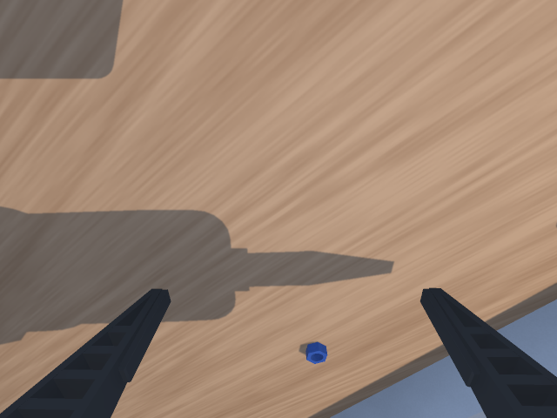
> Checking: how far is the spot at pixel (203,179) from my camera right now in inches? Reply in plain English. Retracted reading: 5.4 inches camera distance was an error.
The depth of the spot at pixel (203,179) is 4 inches.
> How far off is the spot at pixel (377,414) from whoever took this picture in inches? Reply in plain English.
The camera sees the spot at pixel (377,414) at a depth of 6.4 inches.
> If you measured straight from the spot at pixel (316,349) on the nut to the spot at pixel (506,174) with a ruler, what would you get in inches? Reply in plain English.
The direct distance between the spot at pixel (316,349) on the nut and the spot at pixel (506,174) works out to 4.3 inches.
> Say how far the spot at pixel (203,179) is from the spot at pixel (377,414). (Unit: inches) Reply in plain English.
A straight line from the spot at pixel (203,179) to the spot at pixel (377,414) would be 6.4 inches long.
